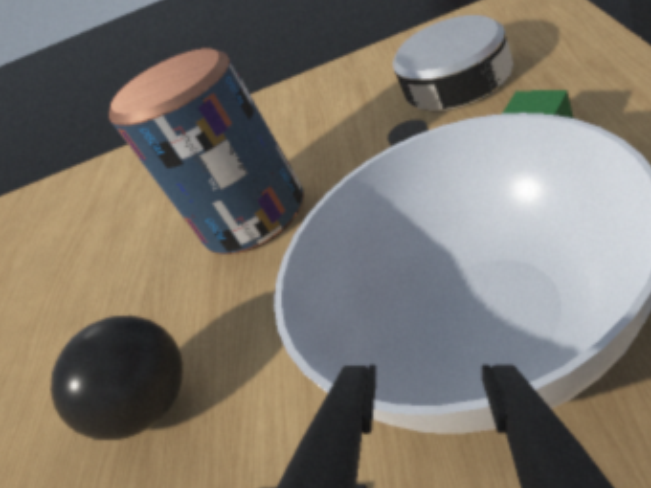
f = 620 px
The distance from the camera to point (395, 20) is 259.4 centimeters.
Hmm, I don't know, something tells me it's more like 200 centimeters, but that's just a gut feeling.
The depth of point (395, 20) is 259.4 centimeters.
